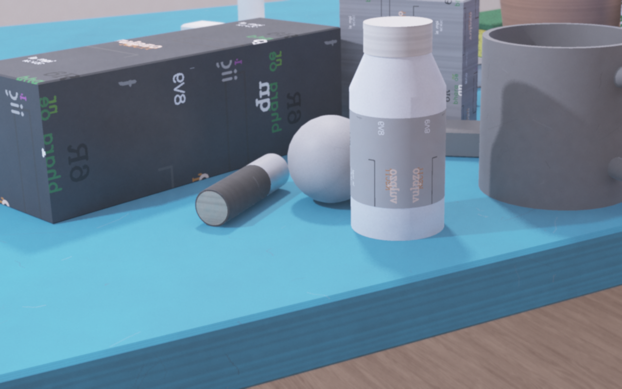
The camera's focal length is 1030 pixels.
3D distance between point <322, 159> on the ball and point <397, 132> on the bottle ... 5.5 cm
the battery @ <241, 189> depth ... 48.7 cm
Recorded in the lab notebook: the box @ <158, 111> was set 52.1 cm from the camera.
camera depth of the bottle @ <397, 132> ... 44.2 cm
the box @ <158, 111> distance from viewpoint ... 52.1 cm
